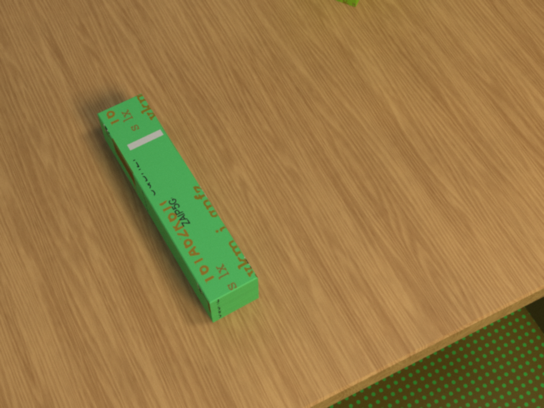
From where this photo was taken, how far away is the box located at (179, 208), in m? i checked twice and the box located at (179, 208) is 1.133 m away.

1.133 m

